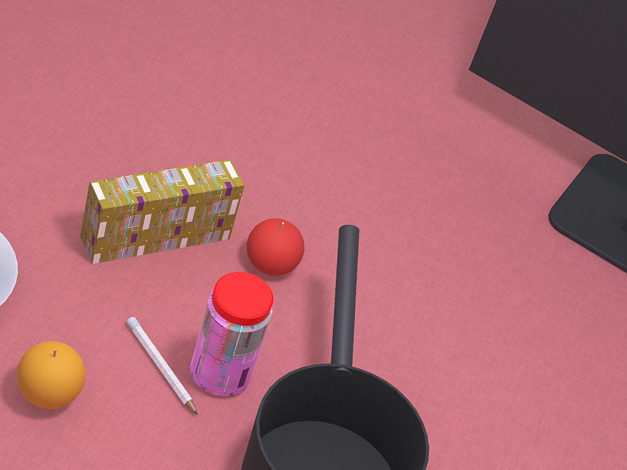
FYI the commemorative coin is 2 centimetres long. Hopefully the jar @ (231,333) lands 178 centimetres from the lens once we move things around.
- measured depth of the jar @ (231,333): 150 centimetres
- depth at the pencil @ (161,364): 158 centimetres
